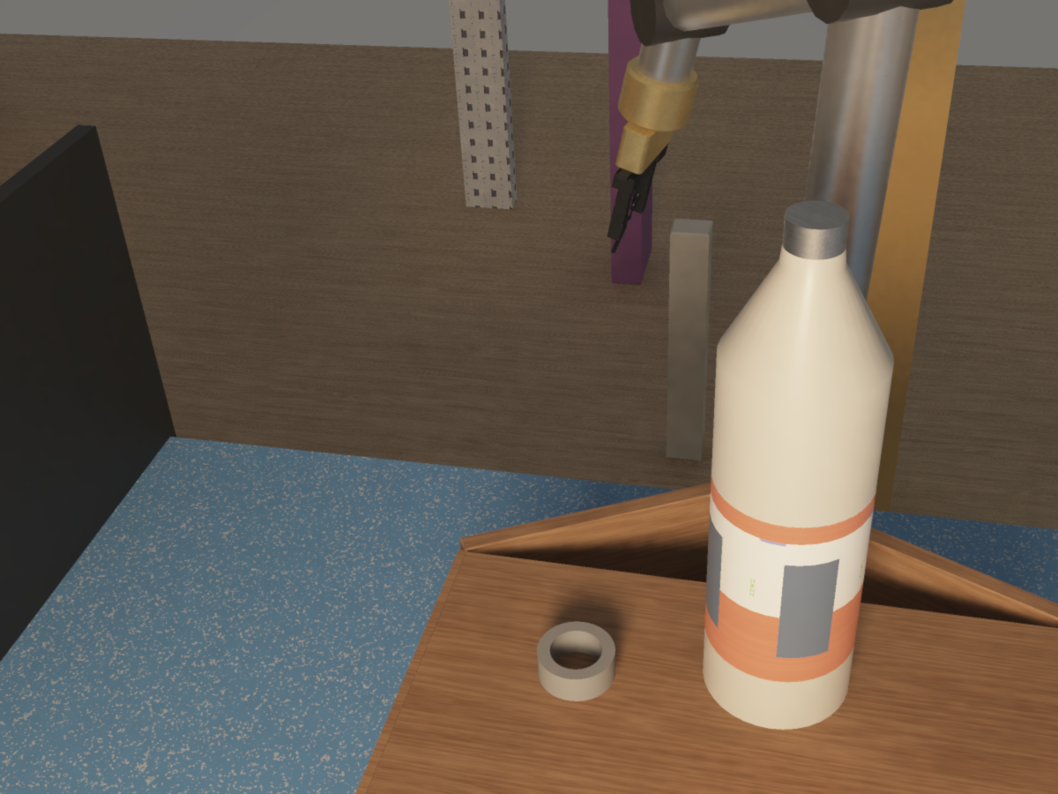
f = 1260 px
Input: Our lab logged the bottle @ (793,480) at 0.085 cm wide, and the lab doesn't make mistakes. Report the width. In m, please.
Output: Roughly 0.085 m. The 0.085 cm figure must have the wrong number or unit.
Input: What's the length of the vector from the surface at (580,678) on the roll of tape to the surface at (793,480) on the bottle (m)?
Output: Approx. 0.201 m
